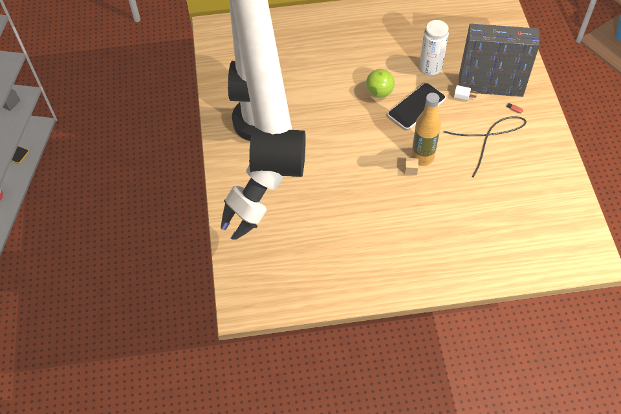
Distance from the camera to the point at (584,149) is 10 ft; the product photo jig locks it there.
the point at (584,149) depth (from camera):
10 ft.
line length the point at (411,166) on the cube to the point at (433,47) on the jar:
1 ft.
